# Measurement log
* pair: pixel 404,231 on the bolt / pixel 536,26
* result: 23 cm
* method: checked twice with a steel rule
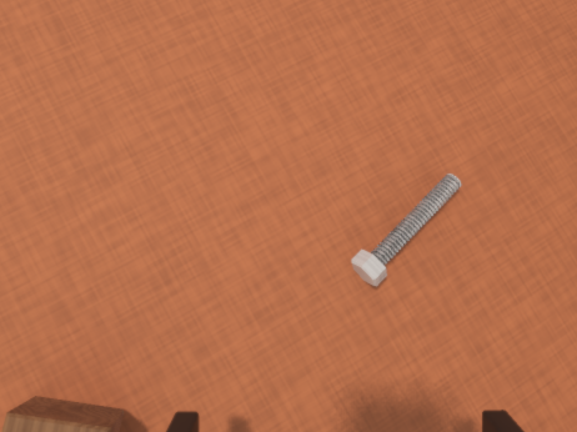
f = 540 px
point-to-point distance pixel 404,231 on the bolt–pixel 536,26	23 cm
